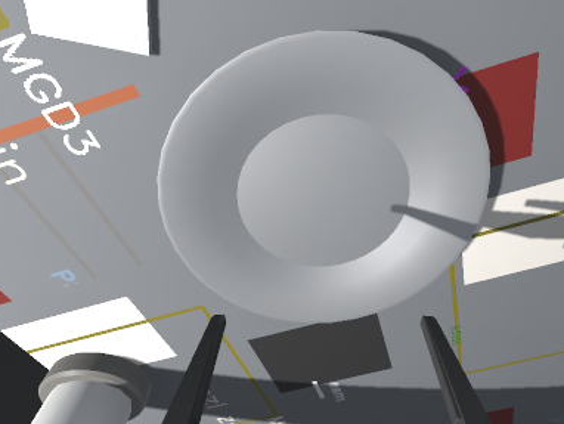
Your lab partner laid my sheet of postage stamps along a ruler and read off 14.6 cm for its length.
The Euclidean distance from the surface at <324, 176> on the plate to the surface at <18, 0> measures 17.6 cm.
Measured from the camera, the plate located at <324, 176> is 21 cm away.
